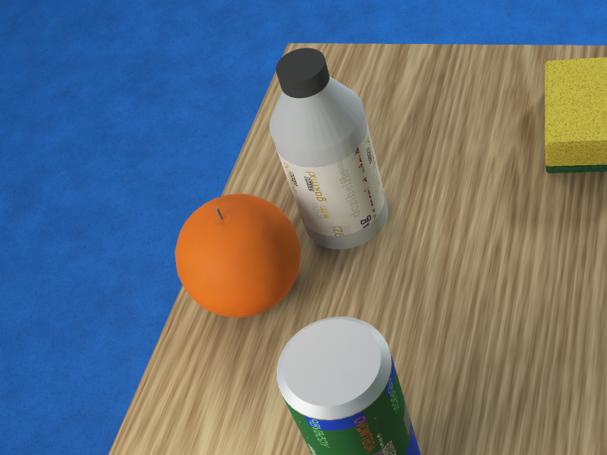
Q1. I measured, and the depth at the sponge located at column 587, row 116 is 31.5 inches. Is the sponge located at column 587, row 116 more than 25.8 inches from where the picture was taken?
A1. Yep

